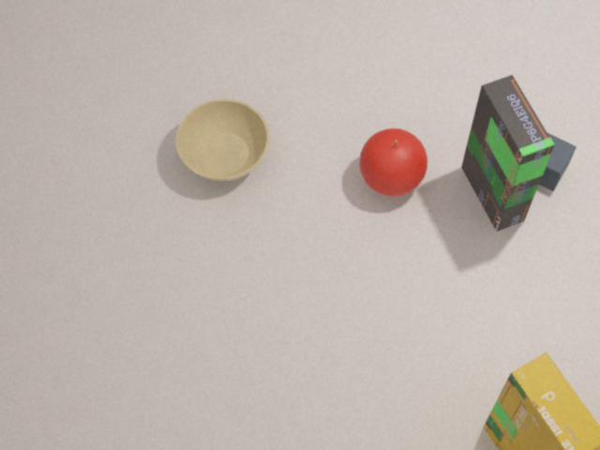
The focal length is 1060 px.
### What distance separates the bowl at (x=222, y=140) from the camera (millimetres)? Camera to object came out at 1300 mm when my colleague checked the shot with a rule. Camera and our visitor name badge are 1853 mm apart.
1300 mm.

